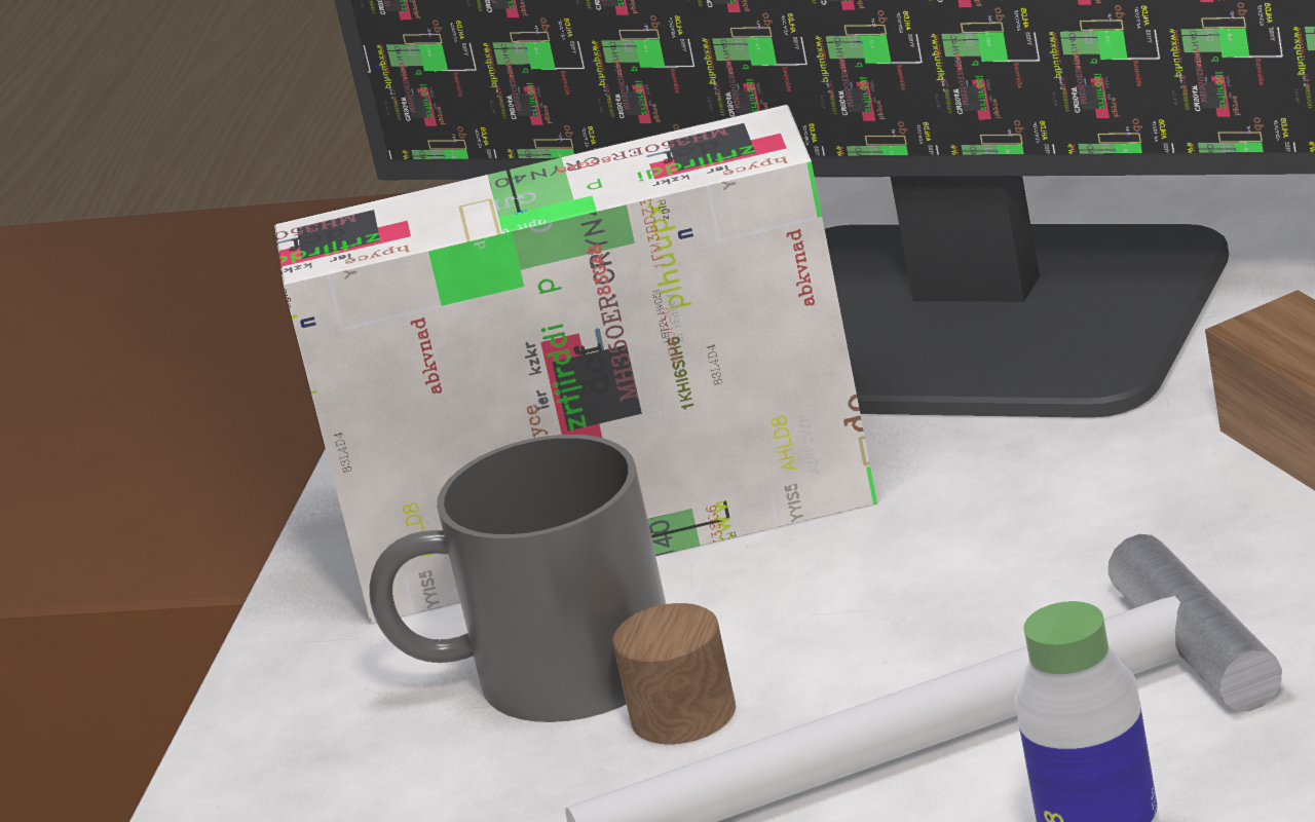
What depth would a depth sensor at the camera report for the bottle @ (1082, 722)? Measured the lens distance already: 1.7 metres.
It's 1.7 metres.
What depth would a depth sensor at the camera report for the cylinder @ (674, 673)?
Depth: 1.86 metres.
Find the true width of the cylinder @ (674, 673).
0.04 metres
